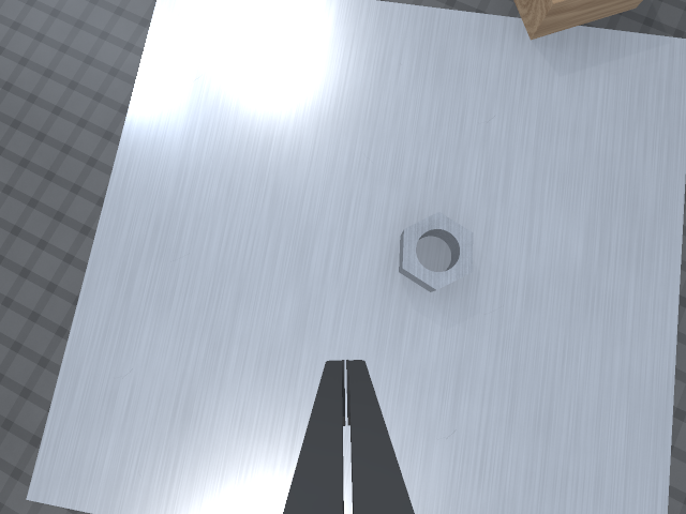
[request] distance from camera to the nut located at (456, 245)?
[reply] Maybe 22.9 cm.
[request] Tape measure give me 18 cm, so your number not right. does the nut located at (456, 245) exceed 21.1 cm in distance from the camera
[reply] No
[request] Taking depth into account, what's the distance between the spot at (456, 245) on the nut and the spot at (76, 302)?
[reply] 18.3 cm
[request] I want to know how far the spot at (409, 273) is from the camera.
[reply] 17.5 cm from the camera.
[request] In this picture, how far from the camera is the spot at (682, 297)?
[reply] The camera is 18.5 cm from the spot at (682, 297).
